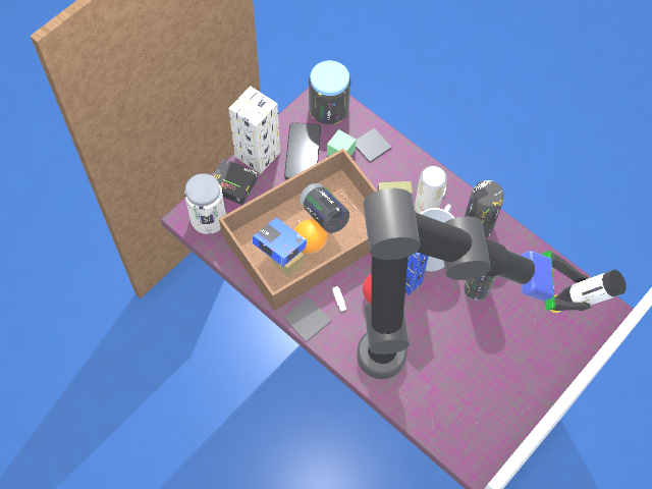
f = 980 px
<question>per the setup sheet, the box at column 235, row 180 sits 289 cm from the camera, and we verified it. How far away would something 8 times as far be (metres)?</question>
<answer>23.12m</answer>
